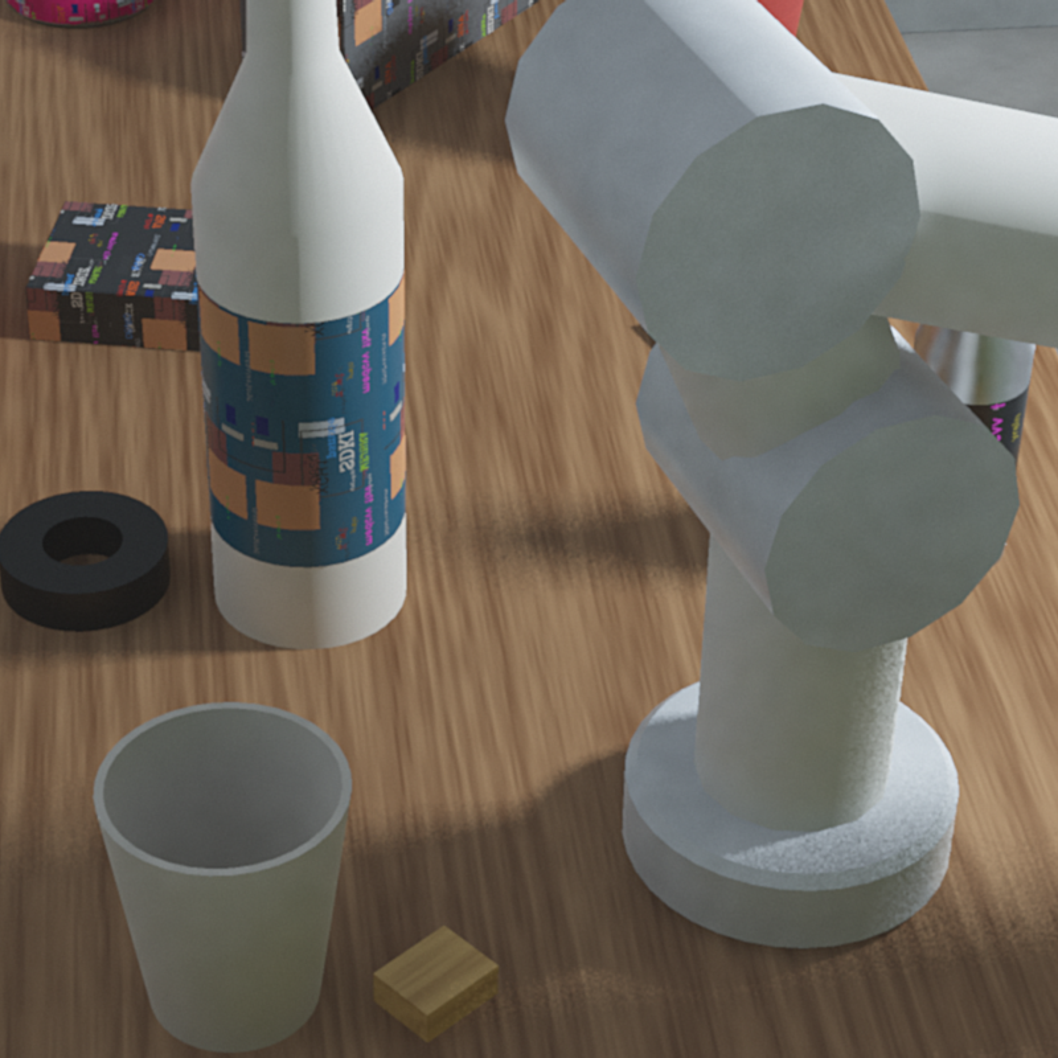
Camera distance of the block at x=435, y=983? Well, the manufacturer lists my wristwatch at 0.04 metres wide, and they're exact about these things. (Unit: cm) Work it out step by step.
Physical size ≈ 3.6 cm
Endpoints: (392, 1013), (480, 952)
Size in pixels = √((480 − 392)² + (1013 − 952)²) = 107 px
Focal length ≈ 2880 px
Depth = focal length × physical size ÷ size in pixels = 2880 × 3.6 ÷ 107 = 96.9 cm
